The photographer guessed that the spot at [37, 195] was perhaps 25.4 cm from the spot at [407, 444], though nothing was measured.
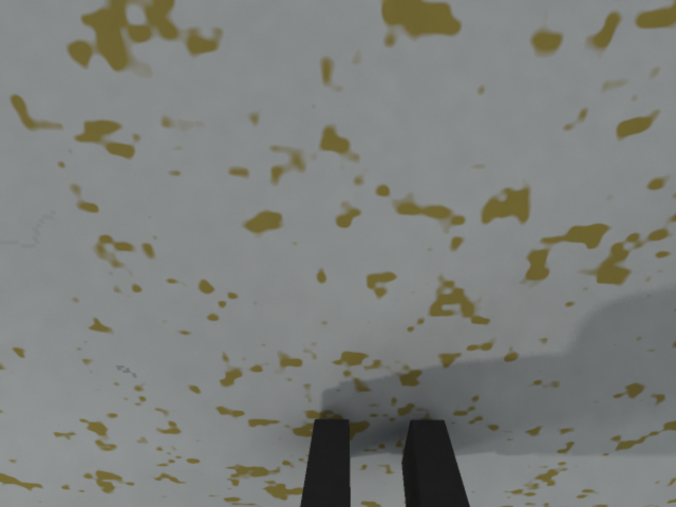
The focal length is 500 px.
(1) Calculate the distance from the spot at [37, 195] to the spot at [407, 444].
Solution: 8.6 cm
